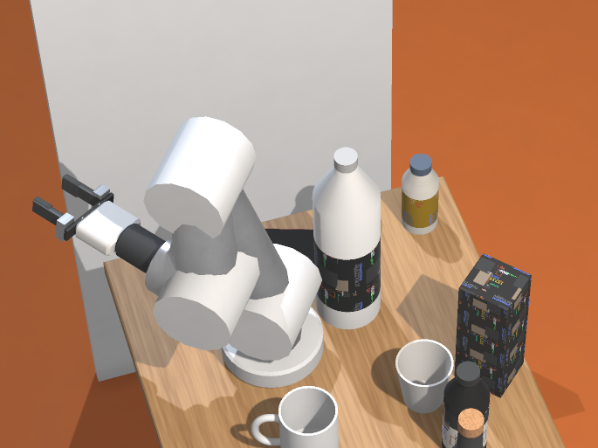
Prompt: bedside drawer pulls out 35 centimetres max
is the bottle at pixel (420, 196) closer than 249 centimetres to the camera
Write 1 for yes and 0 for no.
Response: 0

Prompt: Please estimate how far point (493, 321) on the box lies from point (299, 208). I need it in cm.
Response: 81 centimetres

